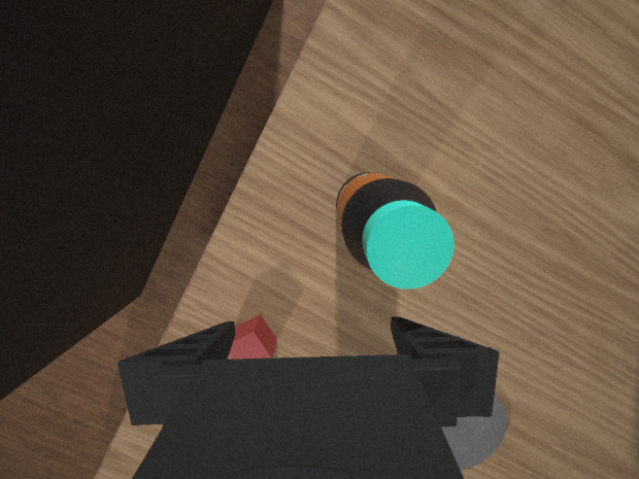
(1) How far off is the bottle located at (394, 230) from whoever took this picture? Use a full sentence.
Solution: The scene depth at the bottle located at (394, 230) is 10.5 cm.
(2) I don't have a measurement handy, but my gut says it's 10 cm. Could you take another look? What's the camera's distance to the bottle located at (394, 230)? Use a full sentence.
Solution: Relative to the camera, the bottle located at (394, 230) sits at a depth of 10.5 cm.
